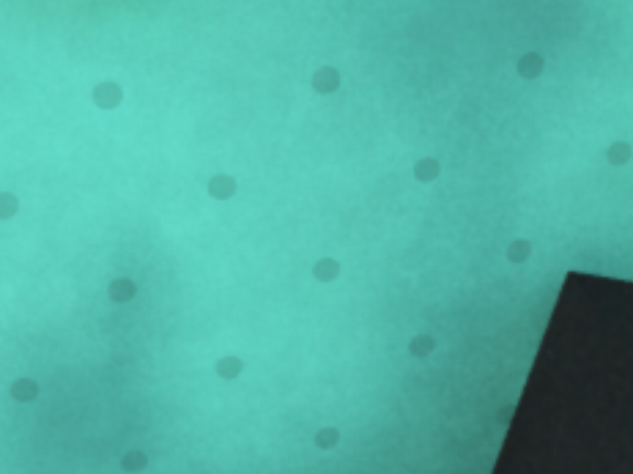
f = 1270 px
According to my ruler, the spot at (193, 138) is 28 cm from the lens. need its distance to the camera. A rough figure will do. 28 cm
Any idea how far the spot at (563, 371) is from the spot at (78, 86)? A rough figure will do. approximately 13 cm
